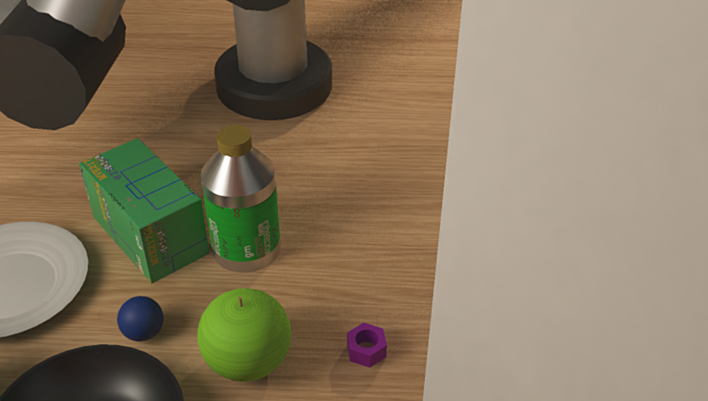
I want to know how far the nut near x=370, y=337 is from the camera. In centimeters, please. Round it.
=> around 74 centimeters
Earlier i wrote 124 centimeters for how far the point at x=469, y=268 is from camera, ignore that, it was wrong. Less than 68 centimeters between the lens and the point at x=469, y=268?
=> yes
